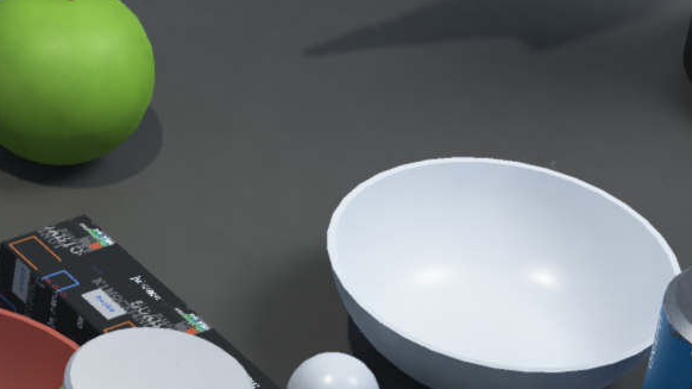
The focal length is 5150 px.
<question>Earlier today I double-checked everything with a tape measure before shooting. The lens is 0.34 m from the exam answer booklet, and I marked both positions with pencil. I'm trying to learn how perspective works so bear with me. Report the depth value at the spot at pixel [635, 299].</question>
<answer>2.23 m</answer>
